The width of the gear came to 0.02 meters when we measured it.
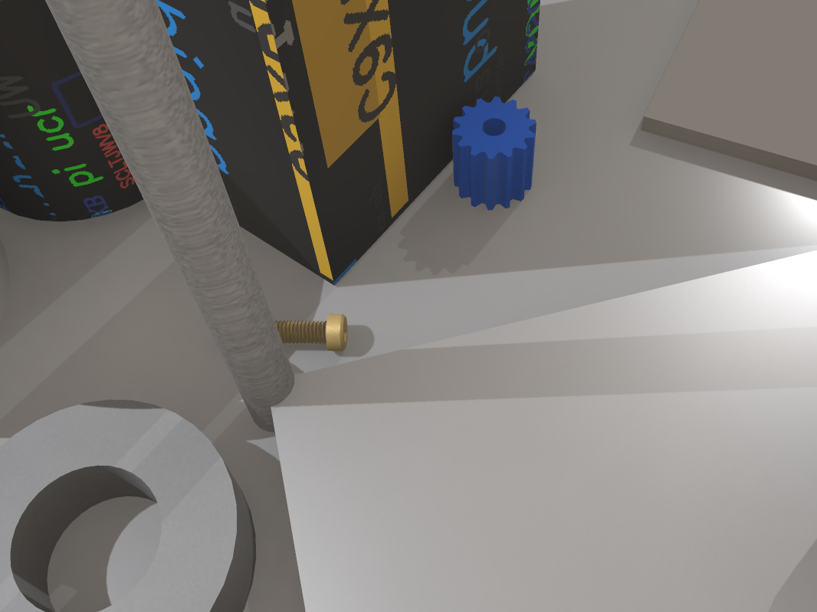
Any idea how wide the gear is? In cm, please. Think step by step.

Actual size ≈ 2.0 cm, as given
There's nothing to calculate: the width is 2.0 cm.
